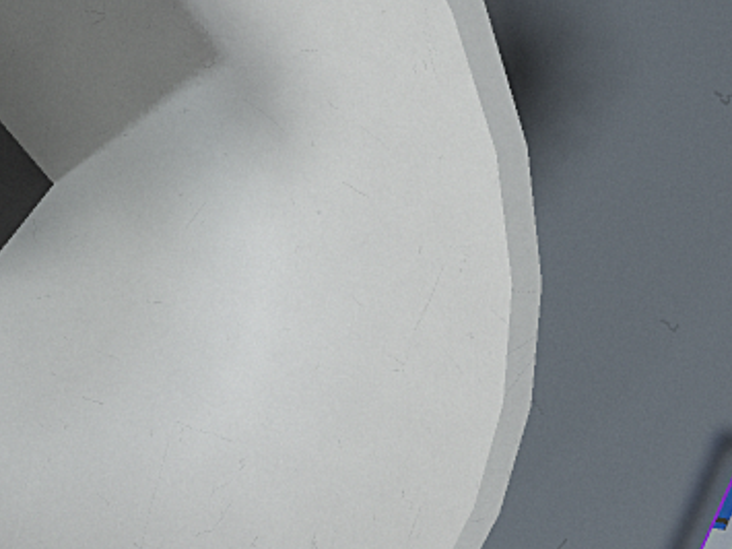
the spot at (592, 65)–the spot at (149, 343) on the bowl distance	6.9 cm
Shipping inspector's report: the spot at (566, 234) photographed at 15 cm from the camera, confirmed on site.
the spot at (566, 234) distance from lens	15 cm
